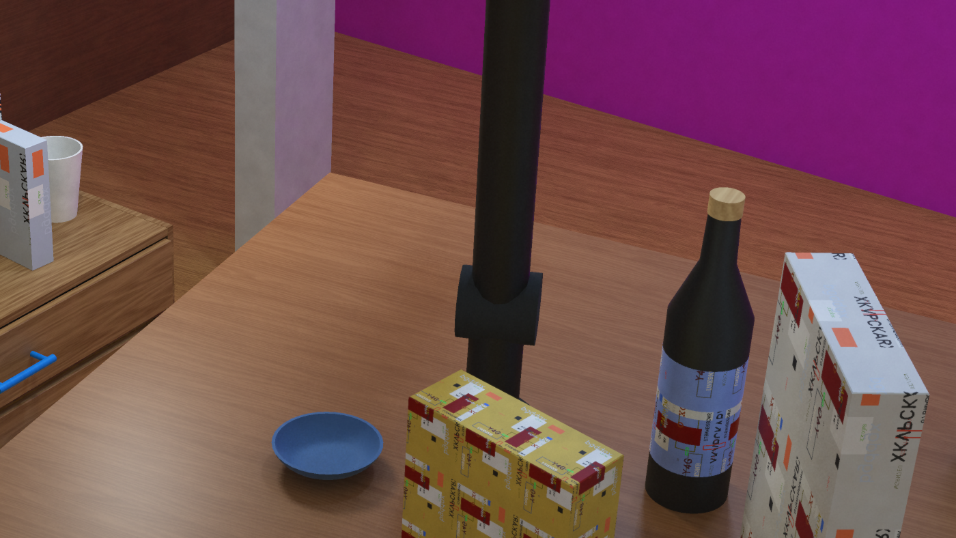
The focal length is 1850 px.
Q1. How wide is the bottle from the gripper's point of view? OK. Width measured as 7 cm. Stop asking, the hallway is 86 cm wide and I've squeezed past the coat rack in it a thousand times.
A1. 7 cm

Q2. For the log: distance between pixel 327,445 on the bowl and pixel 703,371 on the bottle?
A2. roughly 34 cm

